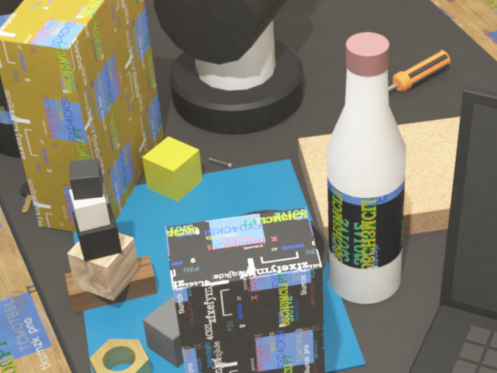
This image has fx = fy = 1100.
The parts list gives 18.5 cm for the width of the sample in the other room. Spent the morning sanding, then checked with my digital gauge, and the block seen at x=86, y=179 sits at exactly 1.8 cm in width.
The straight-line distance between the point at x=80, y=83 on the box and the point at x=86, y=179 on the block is 6.7 cm.
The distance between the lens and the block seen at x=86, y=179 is 61.3 cm.
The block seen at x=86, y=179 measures 1.8 cm across.
